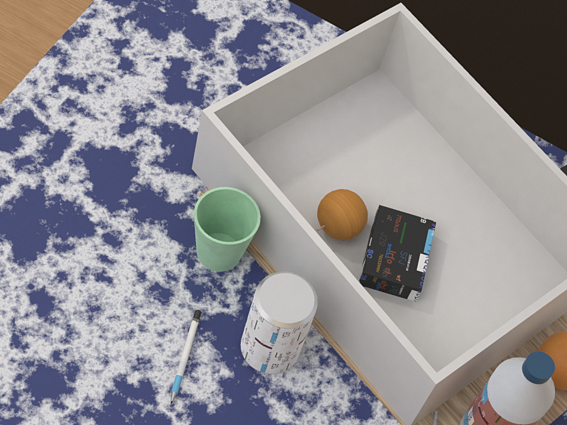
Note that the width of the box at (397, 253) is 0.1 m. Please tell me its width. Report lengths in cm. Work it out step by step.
Actual span ≈ 10.0 cm (given)
No estimate is needed, so the answer is 10.0 cm.
